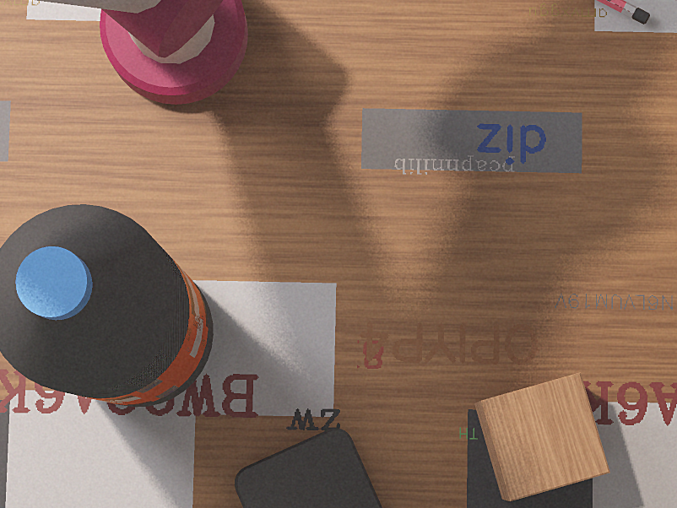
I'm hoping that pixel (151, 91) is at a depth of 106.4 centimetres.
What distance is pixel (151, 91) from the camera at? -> around 105.9 centimetres
